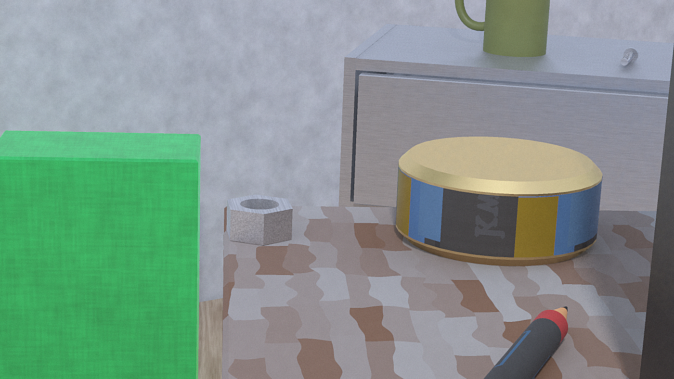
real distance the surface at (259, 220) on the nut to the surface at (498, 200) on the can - 0.098 metres
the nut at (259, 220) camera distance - 0.555 metres
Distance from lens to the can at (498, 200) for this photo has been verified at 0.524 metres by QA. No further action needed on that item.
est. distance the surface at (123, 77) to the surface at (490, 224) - 2.165 metres
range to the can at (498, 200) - 0.524 metres
